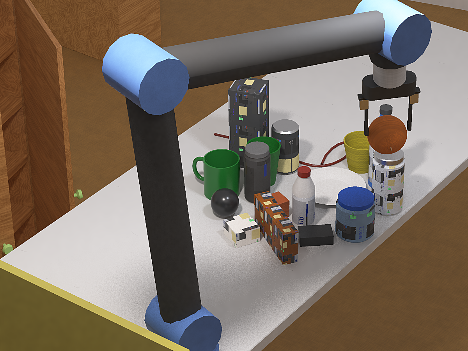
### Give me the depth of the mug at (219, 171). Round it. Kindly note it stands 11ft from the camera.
11ft

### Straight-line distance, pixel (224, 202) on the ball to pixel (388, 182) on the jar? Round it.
about 1ft

